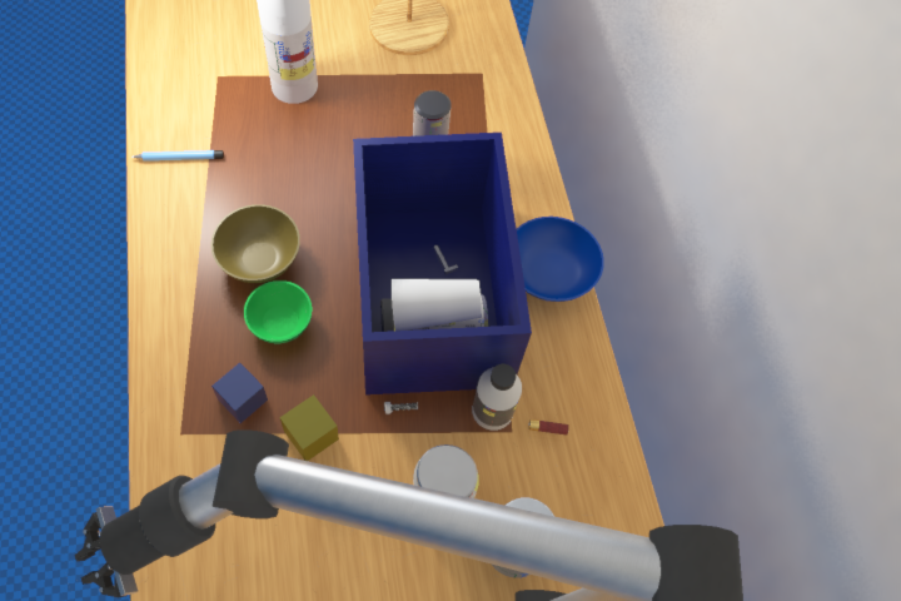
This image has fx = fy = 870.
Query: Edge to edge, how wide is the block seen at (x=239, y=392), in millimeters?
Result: 54
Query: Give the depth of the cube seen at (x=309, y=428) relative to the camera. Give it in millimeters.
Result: 1100
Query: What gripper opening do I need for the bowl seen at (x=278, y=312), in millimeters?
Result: 92
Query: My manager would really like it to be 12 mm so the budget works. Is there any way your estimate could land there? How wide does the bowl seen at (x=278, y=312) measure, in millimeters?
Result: 92
